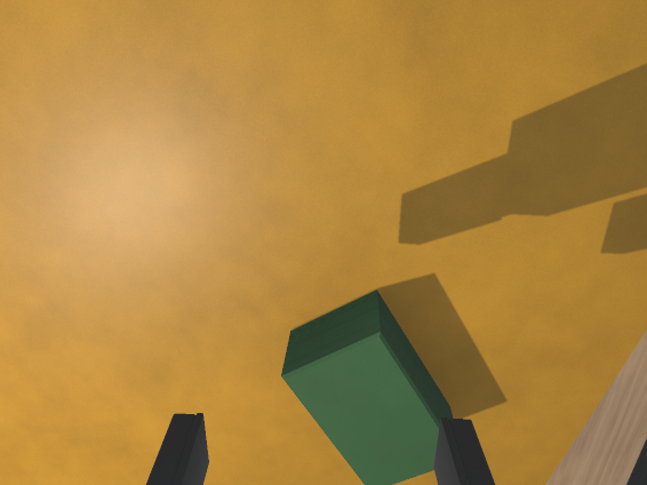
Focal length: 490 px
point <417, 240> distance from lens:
243 millimeters
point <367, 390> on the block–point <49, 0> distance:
223 millimeters
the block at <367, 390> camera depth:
232 millimeters
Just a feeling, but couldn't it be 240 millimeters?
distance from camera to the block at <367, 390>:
232 millimeters
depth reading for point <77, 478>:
331 millimeters
